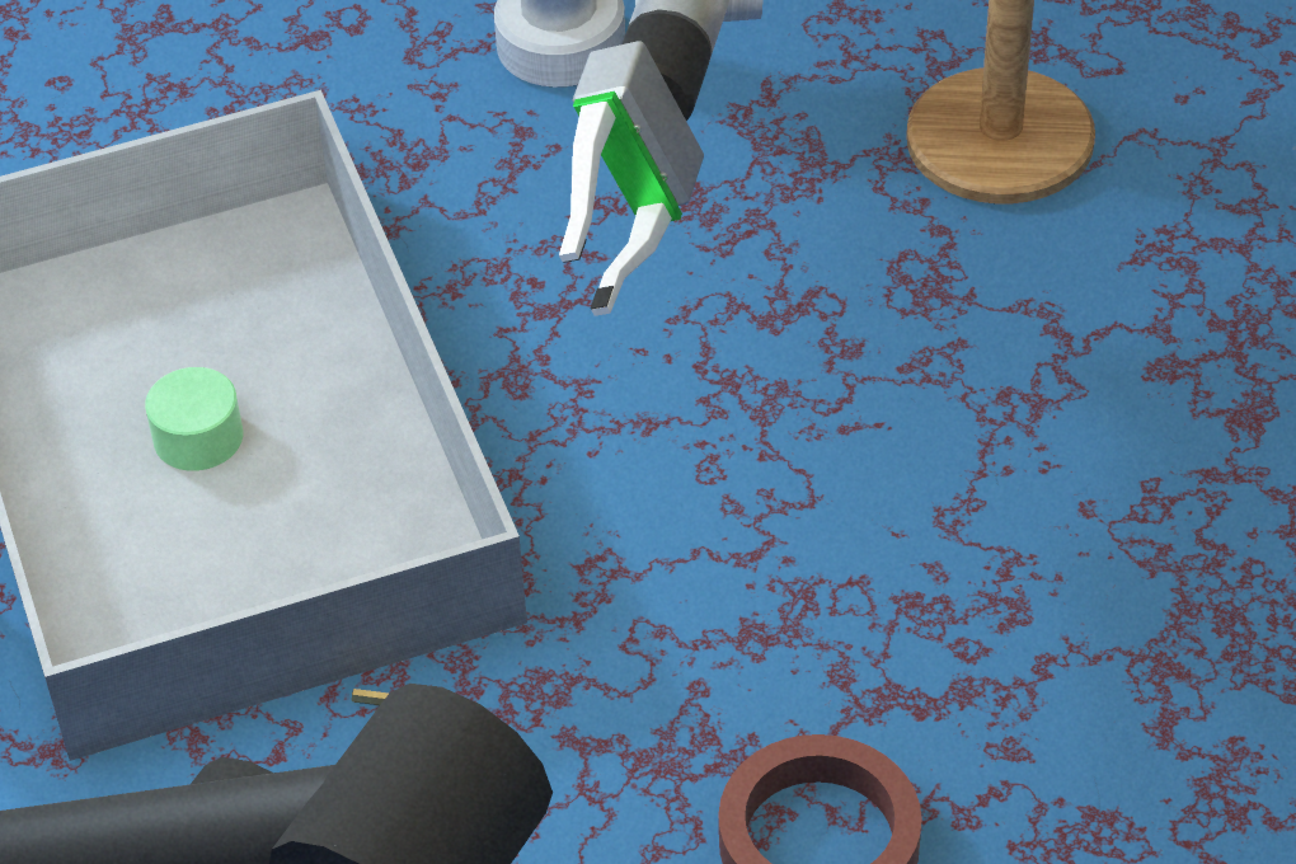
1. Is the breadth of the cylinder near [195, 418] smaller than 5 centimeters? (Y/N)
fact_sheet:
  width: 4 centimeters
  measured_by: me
Y
